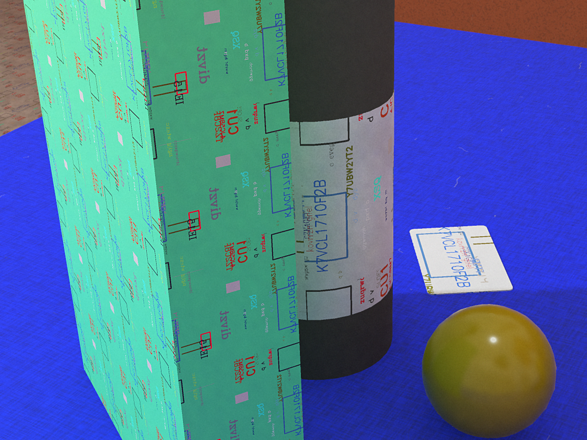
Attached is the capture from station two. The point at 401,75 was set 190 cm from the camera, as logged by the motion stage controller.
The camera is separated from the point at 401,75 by 190 cm.
